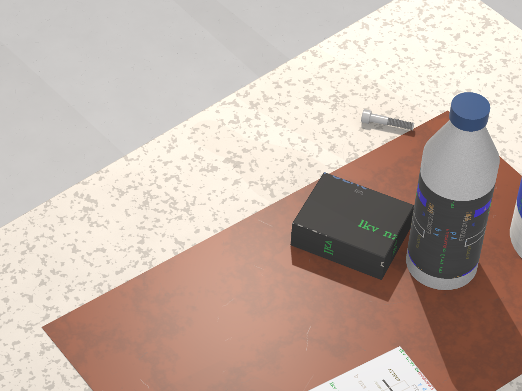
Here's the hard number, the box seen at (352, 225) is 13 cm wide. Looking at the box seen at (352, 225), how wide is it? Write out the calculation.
True size ≈ 13.0 cm (your figure)
There's nothing to calculate: the width is 13.0 cm.
